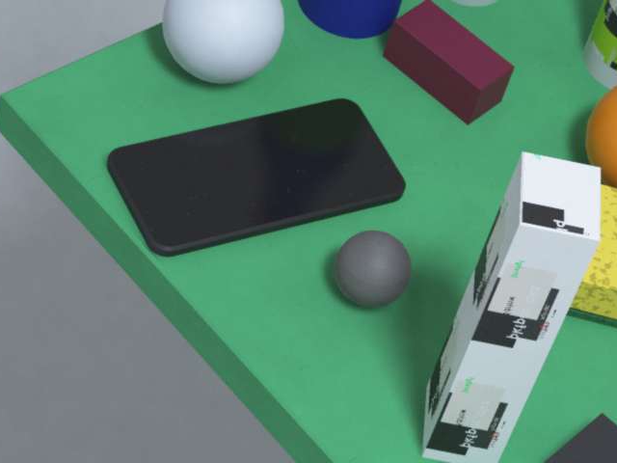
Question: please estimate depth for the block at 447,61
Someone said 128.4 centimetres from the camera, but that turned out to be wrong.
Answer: 135.5 centimetres

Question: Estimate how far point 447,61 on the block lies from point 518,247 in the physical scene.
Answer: 28.4 centimetres

